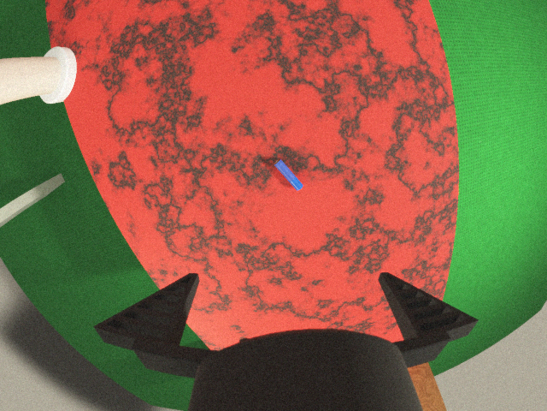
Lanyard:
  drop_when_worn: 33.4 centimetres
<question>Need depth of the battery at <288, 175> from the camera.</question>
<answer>approx. 28 centimetres</answer>
